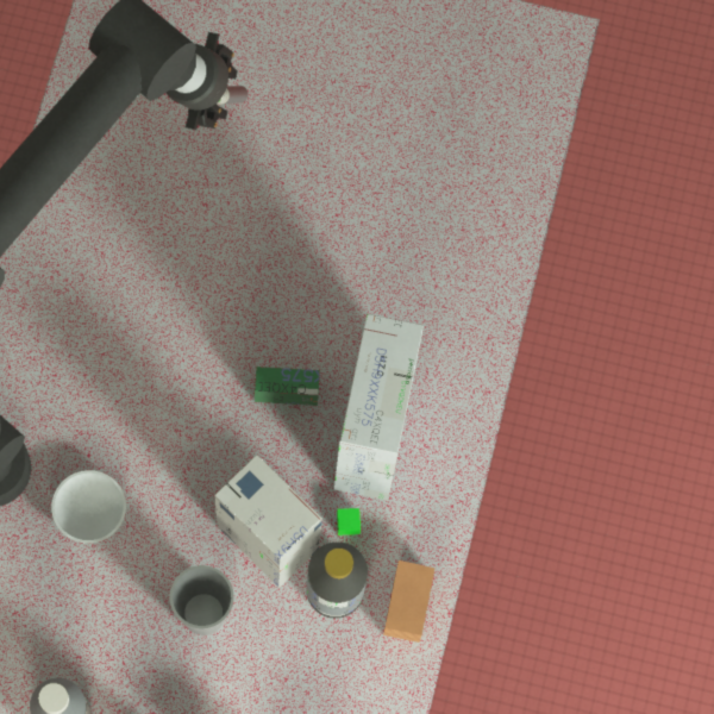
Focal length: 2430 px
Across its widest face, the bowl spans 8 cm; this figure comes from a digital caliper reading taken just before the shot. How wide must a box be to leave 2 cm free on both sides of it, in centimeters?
Going by the figure you gave, it's 12 cm.

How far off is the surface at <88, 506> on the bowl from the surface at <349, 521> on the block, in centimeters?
29 cm

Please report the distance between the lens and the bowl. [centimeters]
270 cm.

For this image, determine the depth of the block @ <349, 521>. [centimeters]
The camera is 267 cm from the block @ <349, 521>.

